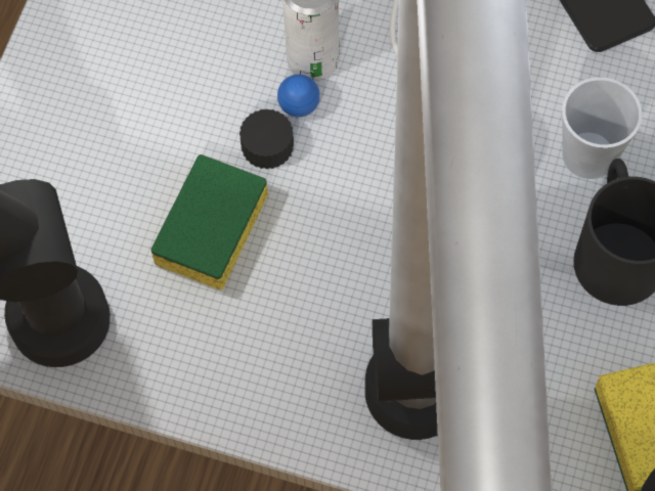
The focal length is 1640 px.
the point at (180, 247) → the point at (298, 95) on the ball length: 0.19 metres.
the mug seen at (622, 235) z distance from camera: 1.58 metres.
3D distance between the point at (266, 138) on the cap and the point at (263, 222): 0.08 metres.
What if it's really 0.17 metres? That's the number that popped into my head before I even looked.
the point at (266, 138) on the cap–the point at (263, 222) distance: 0.08 metres.
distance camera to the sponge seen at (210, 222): 1.55 metres.
